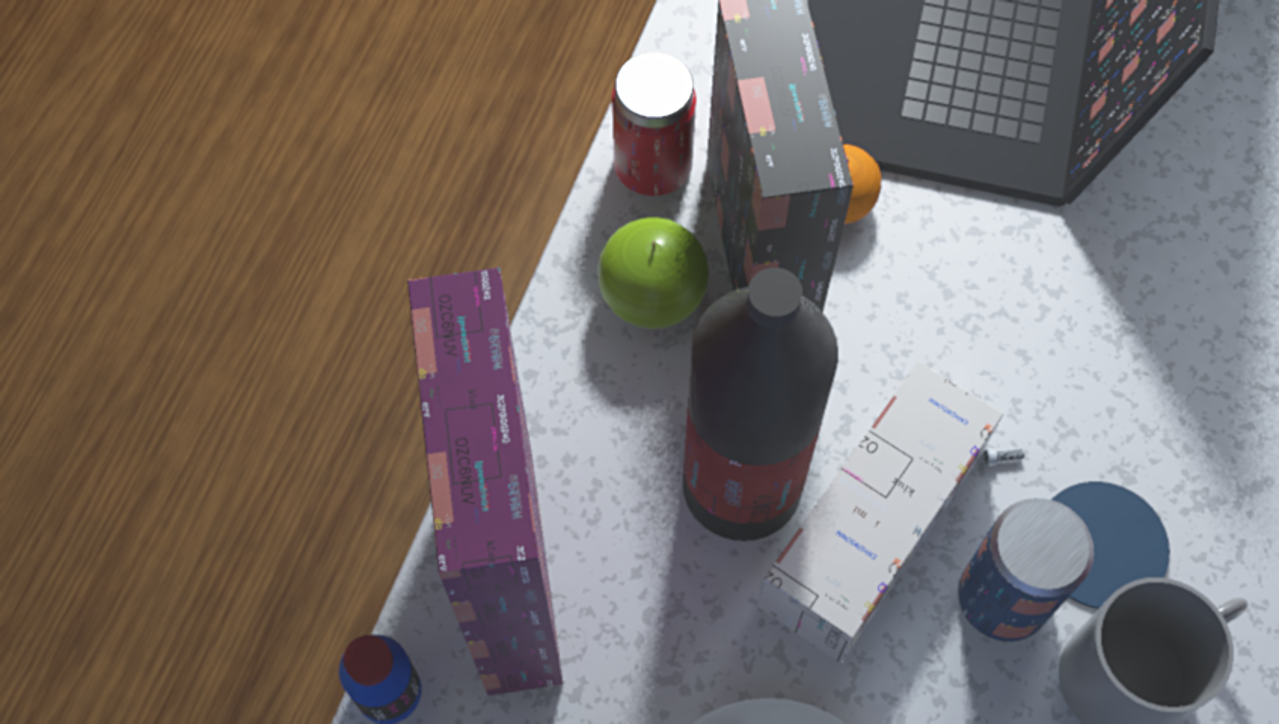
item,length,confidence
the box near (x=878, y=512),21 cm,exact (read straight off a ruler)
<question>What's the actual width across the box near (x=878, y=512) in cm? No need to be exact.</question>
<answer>7 cm</answer>
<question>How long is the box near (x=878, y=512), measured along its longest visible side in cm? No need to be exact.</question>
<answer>21 cm</answer>
